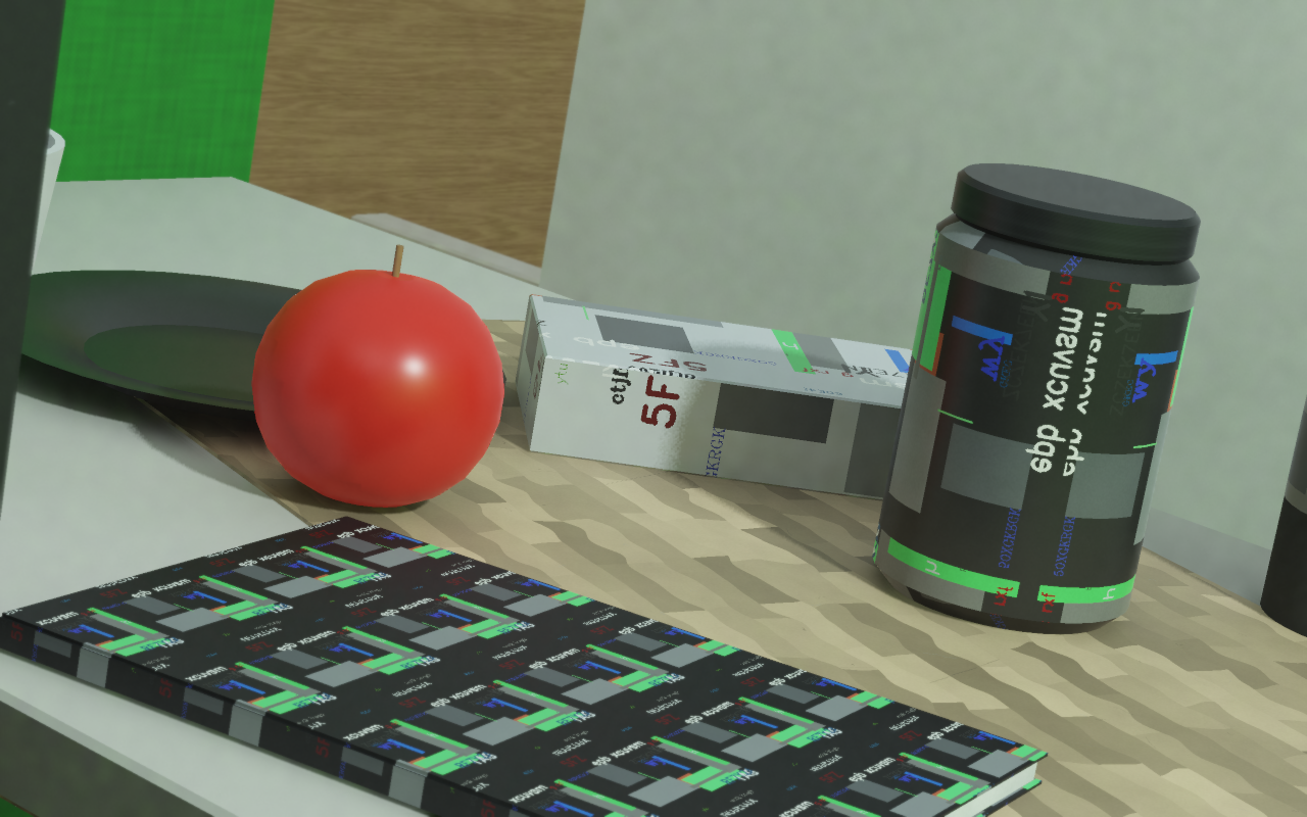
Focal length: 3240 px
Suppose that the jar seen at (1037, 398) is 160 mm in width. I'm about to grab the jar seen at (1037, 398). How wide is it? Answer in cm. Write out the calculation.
Physical span = 16.0 cm (your figure)
No estimate is needed, so the answer is 16.0 cm.
